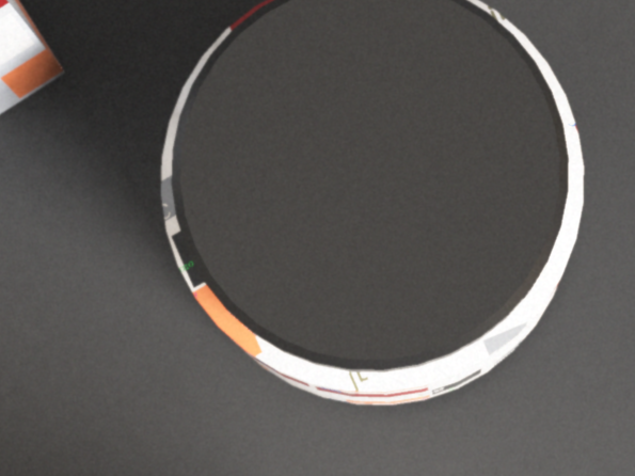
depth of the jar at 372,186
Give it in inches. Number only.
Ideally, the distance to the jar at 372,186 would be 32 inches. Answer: 29
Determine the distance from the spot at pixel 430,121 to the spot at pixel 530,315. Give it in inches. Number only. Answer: 2
